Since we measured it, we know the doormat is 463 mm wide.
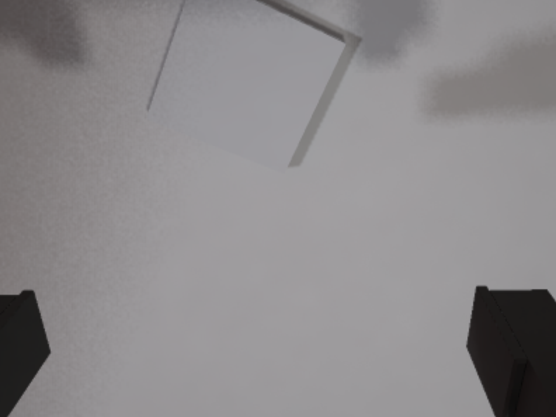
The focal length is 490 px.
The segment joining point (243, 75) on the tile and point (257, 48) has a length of 10 mm.
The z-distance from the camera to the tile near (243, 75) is 168 mm.
